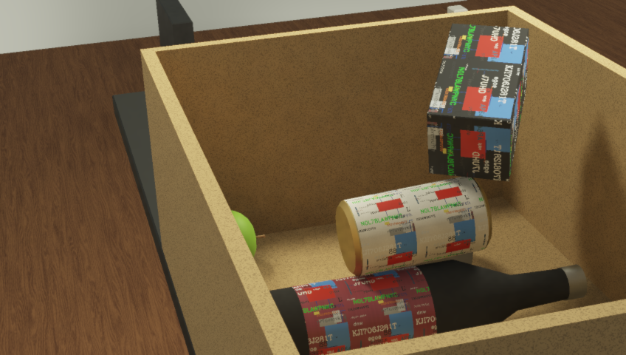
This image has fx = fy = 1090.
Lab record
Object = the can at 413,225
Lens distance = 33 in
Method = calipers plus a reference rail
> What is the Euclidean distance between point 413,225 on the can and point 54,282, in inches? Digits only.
84
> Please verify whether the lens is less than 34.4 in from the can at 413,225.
yes
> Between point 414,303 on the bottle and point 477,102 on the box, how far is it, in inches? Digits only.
6.4
